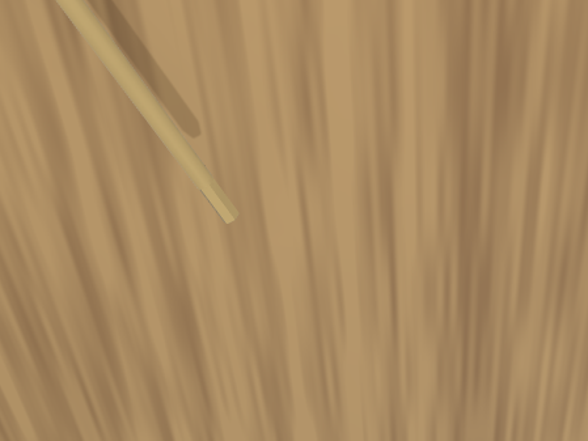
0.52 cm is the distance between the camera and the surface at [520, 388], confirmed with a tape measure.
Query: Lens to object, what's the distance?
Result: That 0.52 cm doesn't fit this picture. I'd estimate 20.7 cm.
